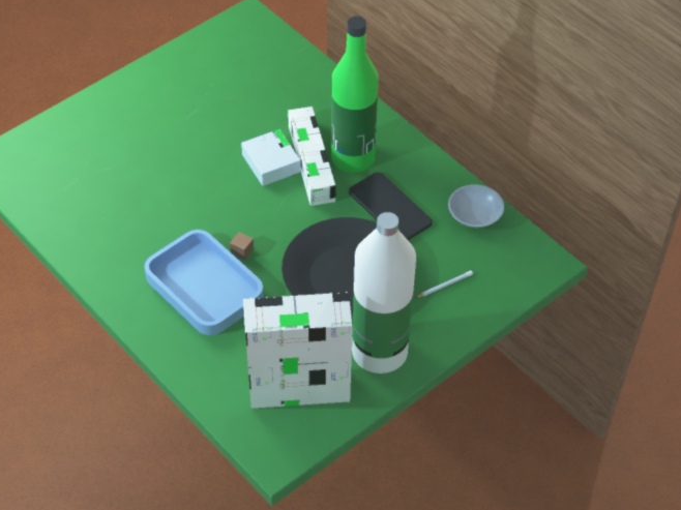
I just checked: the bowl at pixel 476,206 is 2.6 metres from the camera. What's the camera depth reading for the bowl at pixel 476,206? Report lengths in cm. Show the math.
Distance ≈ 260.0 cm (given)
There's nothing to calculate: the depth is 260.0 cm.
